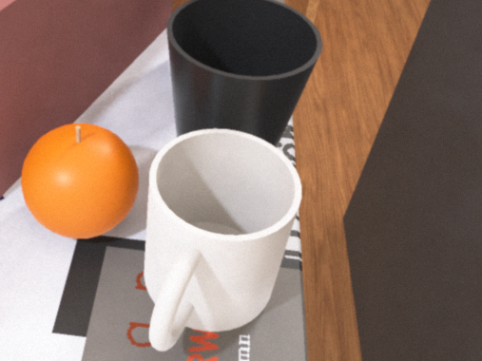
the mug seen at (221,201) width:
0.068 metres
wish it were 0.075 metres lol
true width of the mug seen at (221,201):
0.068 metres
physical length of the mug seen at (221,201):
0.105 metres
